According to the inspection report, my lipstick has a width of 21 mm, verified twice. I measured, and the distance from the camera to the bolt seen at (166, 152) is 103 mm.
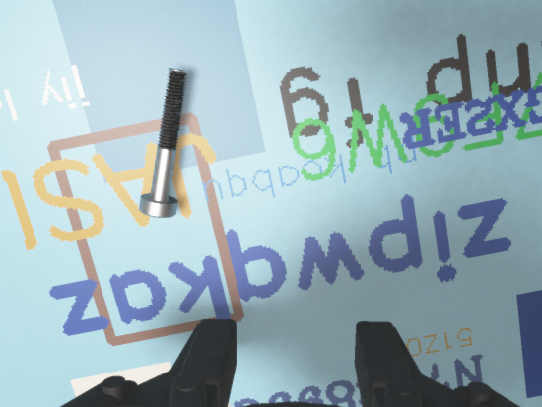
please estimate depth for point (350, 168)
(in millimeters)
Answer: 109
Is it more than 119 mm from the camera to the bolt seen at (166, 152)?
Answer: No.
